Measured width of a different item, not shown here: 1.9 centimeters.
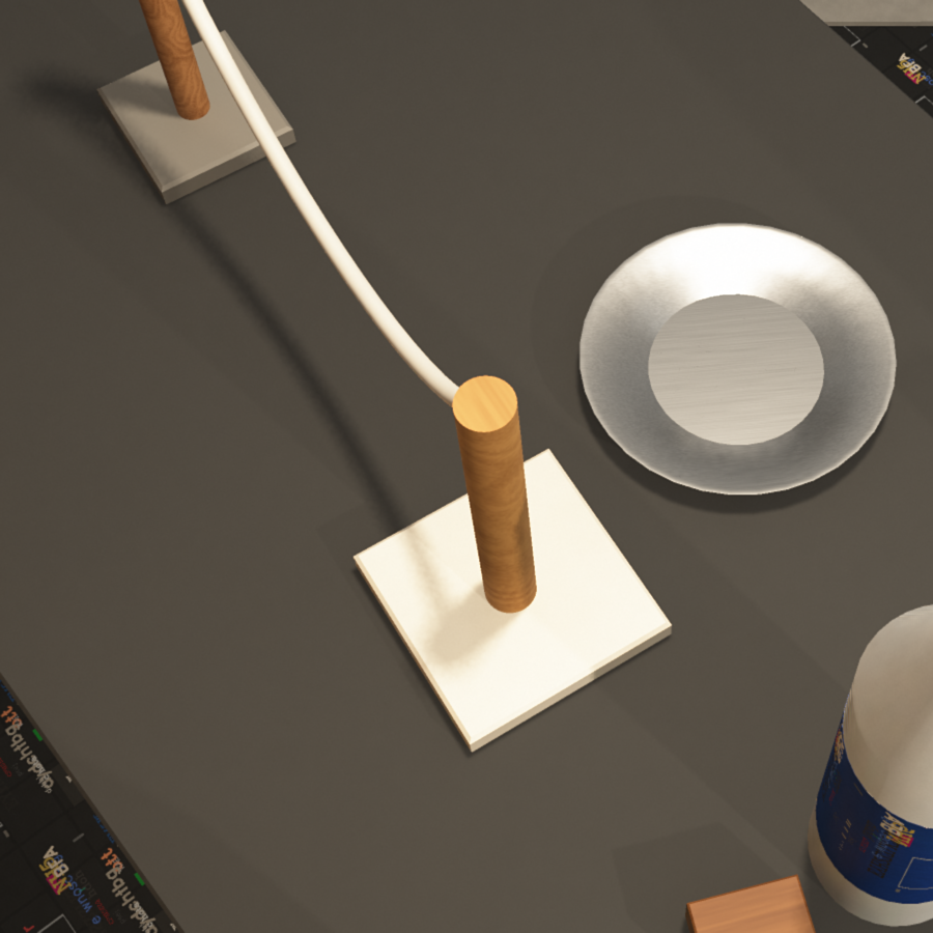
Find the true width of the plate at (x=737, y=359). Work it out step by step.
Distance from the camera ≈ 92.0 cm
Edges: (580, 358), (895, 358)
Size in pixels = 895 - 580 = 315 px
Focal length ≈ 1810 px
Real size = distance from the camera · size in pixels / focal length = 92.0 · 315 / 1810 = 16.0 cm
